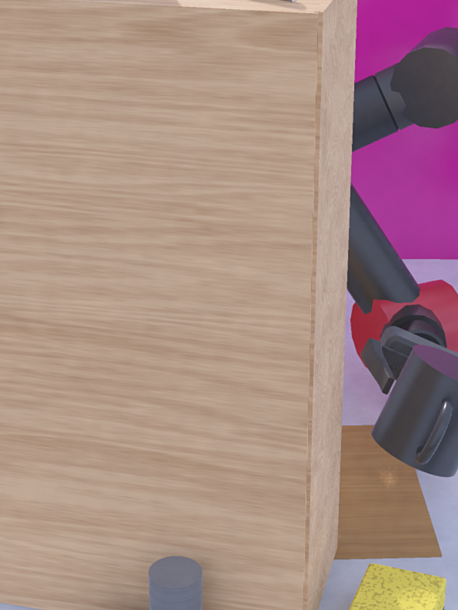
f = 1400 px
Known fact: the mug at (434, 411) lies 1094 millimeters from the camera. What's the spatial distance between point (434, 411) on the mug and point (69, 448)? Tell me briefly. Straight line: 286 millimeters.
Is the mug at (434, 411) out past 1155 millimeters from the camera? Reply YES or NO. NO
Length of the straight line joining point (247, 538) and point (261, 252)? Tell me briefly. Straight line: 226 millimeters.
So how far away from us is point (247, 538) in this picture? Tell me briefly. Depth: 1018 millimeters.
